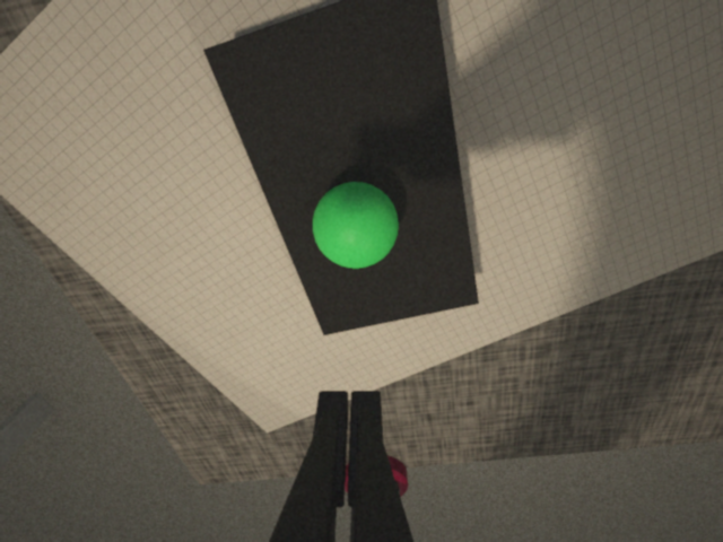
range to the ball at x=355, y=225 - 0.207 meters
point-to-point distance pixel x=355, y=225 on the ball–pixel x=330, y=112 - 0.08 meters
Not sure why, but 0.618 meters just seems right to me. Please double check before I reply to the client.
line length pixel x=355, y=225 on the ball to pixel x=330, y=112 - 0.08 meters
